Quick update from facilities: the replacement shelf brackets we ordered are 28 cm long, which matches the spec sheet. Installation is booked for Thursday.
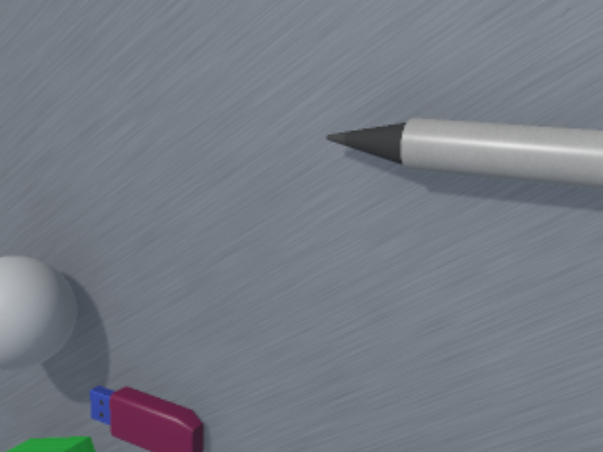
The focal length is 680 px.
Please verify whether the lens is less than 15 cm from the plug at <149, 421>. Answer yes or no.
no
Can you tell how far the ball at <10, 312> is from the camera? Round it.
about 24 cm
